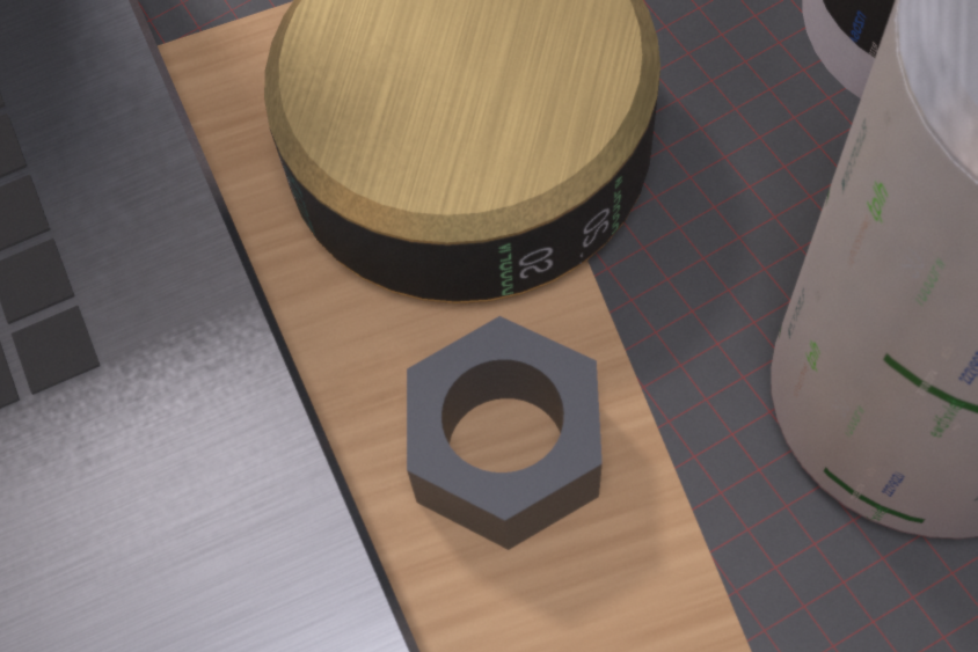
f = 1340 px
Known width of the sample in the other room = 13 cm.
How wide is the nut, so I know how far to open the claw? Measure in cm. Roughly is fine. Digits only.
4

